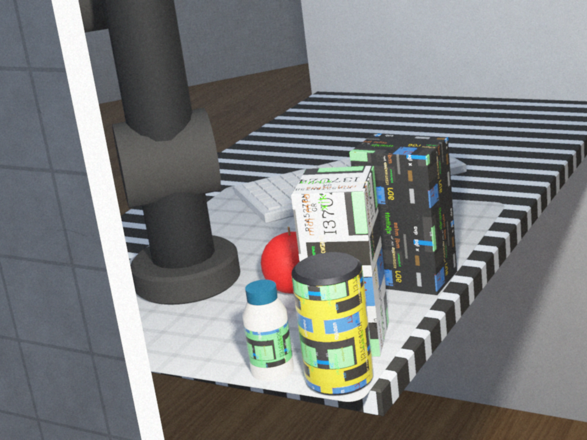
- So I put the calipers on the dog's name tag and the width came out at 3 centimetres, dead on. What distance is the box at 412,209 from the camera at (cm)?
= 115.6
